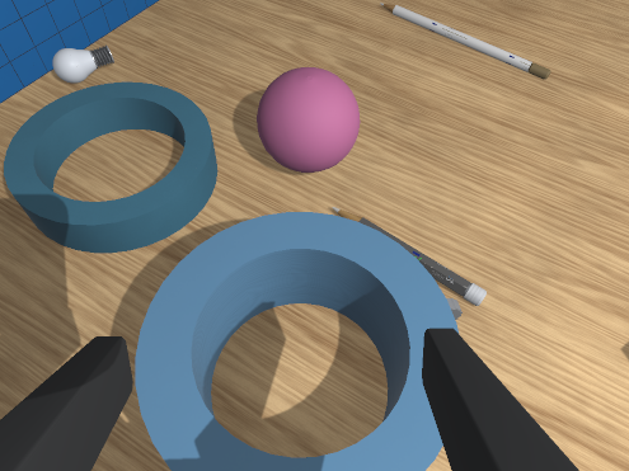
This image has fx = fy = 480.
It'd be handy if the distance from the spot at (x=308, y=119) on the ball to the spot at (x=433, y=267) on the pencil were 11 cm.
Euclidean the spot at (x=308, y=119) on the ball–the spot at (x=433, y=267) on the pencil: 9.5 cm
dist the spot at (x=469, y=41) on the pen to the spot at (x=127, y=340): 30.4 cm
